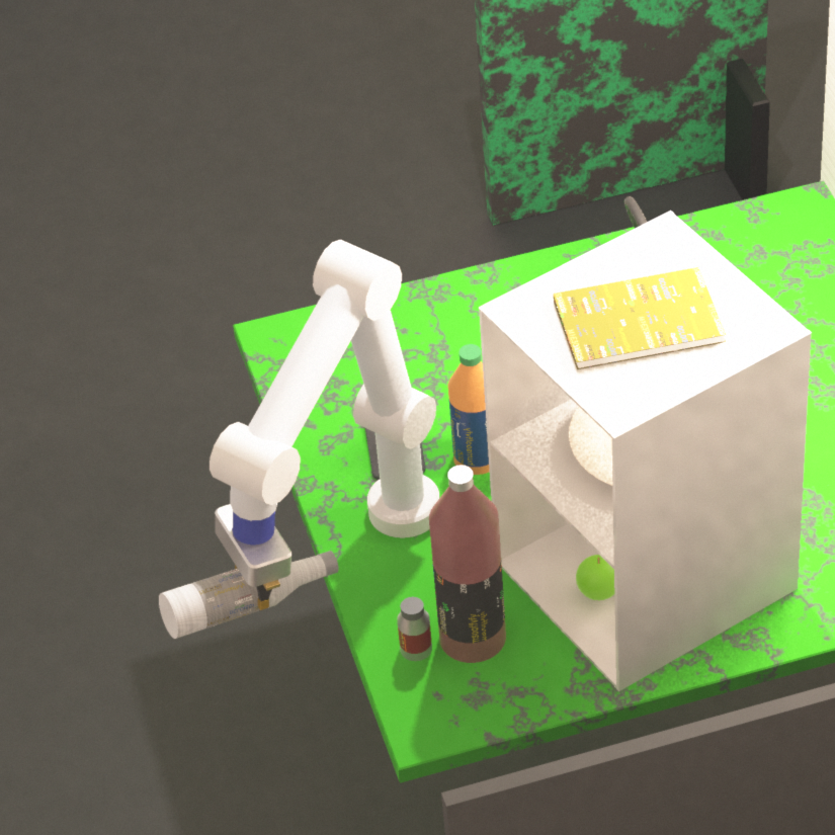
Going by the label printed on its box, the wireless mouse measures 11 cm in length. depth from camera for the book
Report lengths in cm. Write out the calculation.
True size ≈ 18.8 cm
Opposite edges: (564, 331), (714, 303)
Size in the image = √((714 − 564)² + (331 − 303)²) = 153 px
Focal length ≈ 2830 px
Depth = focal length × true size ÷ size in the image = 2830 × 18.8 ÷ 153 = 347.7 cm
